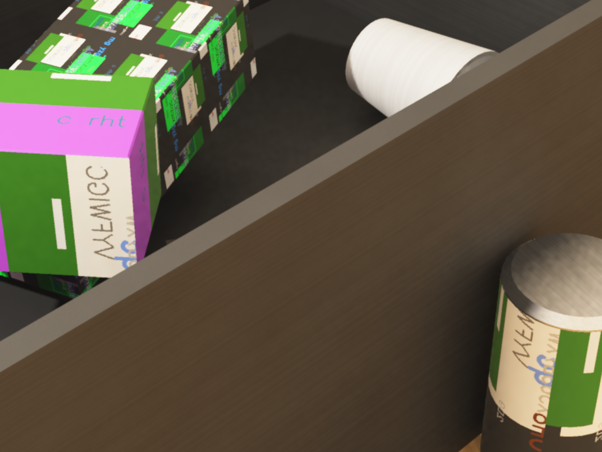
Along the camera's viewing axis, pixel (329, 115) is 37.1 inches out.
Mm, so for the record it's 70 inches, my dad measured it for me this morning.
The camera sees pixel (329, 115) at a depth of 70 inches.
